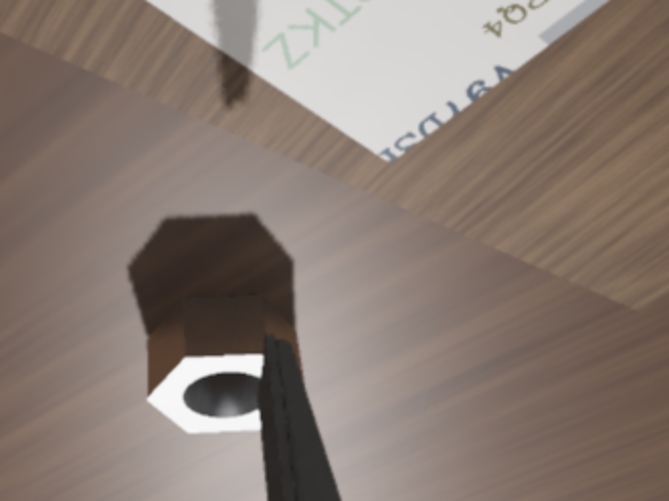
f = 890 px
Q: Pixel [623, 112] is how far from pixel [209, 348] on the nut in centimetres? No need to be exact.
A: 8cm
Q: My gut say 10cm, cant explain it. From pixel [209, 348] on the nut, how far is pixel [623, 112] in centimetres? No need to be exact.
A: 8cm
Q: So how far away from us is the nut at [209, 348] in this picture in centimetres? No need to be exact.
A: 16cm
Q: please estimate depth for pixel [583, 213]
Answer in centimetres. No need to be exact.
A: 16cm
